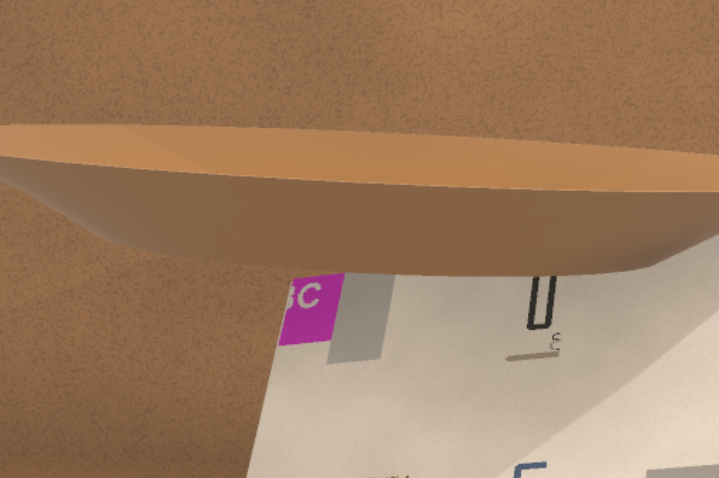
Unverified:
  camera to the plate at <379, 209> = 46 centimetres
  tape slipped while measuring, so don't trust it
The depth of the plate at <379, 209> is 40.8 centimetres.
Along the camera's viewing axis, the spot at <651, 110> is 63.8 centimetres out.
